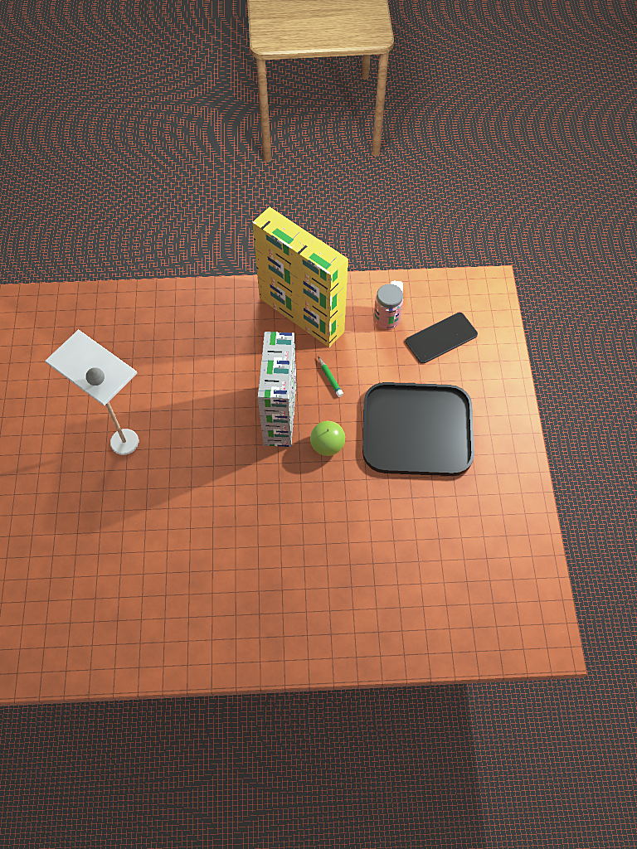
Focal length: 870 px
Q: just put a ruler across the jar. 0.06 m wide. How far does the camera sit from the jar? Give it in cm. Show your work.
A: Physical span = 6.0 cm (your figure)
Opposite edges: (375, 305), (401, 307)
Apparent span = sqrt((401 - 375)^2 + (307 - 305)^2) = 26 px
Distance from the camera = focal length * physical span / apparent span = 870 * 6.0 / 26 = 200.8 cm
